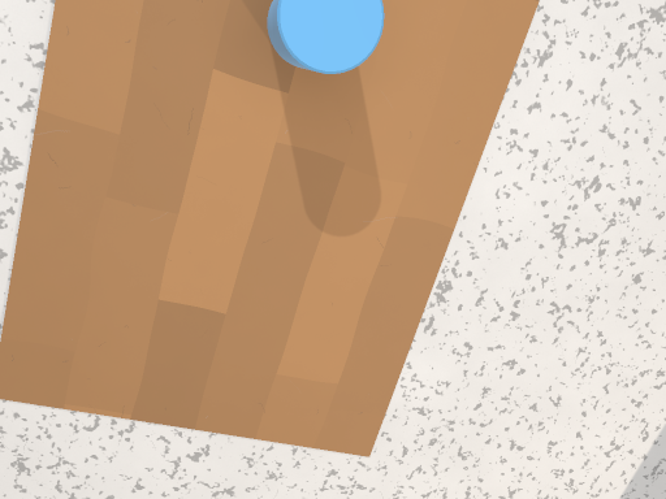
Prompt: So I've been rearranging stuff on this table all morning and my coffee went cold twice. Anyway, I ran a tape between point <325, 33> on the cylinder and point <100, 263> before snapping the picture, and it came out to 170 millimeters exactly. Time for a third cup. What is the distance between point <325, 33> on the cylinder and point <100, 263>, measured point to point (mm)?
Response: 170 millimeters.

